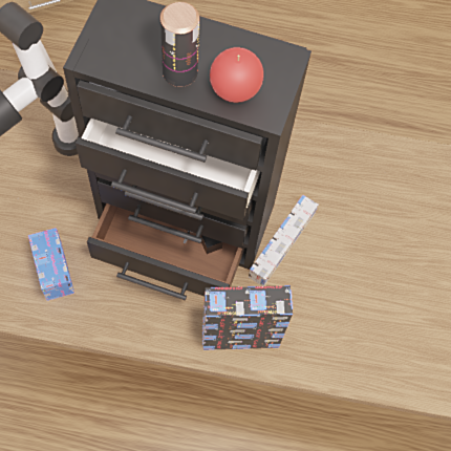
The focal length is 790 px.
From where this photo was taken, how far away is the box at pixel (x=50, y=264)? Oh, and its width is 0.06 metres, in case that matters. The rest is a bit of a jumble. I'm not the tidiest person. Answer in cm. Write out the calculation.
Actual size = 6.0 cm, as given
Endpoints: (37, 268), (65, 260)
Size in pixels = √((65 − 37)² + (268 − 260)²) = 29 px
Depth = focal length × actual size / size in pixels = 790 × 6.0 / 29 = 163.4 cm
